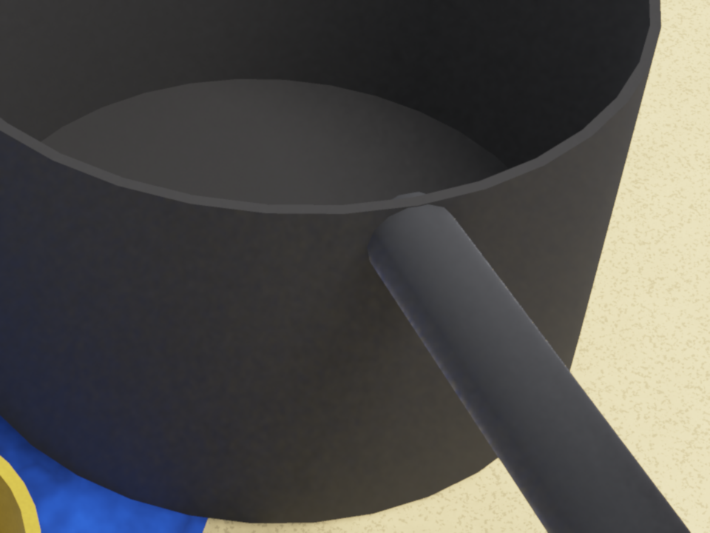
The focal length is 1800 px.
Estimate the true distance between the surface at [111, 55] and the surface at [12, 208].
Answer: 0.167 meters
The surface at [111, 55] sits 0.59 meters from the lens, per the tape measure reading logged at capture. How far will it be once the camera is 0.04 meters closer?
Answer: 0.55 meters
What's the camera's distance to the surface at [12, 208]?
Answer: 0.433 meters
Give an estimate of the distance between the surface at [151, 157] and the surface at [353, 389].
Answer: 0.164 meters
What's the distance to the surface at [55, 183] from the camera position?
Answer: 0.415 meters
